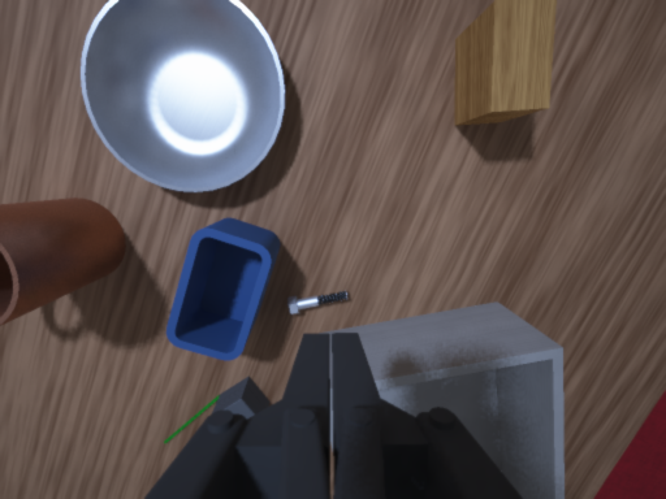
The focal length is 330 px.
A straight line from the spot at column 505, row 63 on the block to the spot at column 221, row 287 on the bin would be 283 mm long.
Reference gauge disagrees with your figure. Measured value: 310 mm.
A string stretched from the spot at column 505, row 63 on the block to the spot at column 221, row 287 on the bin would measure 310 mm.
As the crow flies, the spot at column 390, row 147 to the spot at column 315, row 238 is 114 mm.
